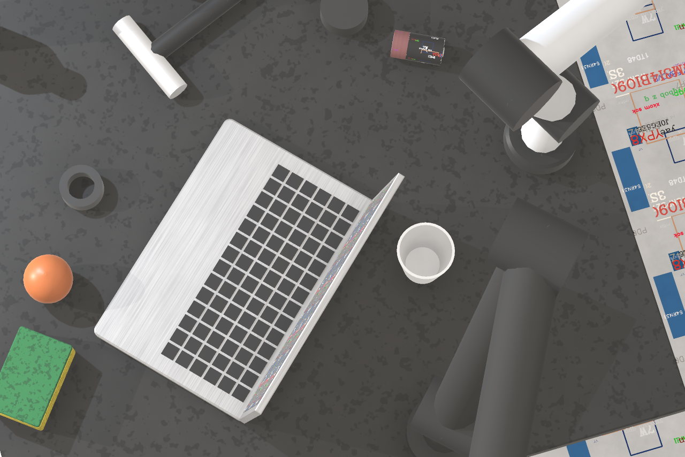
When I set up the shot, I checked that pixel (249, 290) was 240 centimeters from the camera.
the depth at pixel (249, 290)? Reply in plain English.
The camera is 240 centimeters from pixel (249, 290).

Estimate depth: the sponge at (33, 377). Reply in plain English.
The depth is 235 centimeters.

